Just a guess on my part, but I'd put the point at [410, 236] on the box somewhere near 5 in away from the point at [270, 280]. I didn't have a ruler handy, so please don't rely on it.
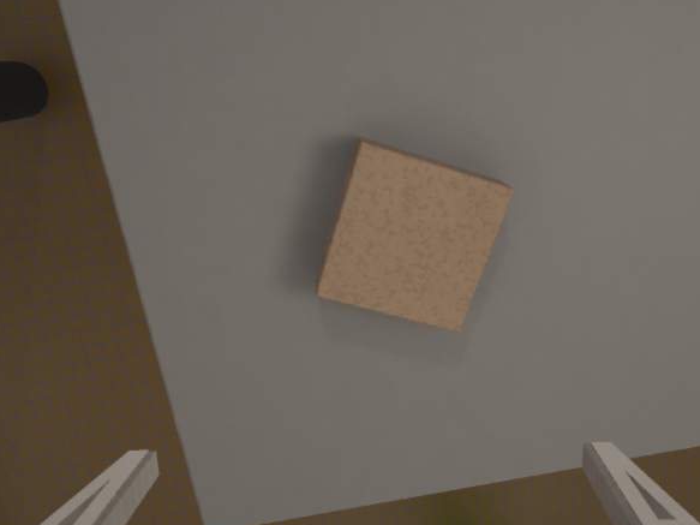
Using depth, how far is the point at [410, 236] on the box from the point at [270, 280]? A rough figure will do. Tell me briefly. Approximately 3 in.
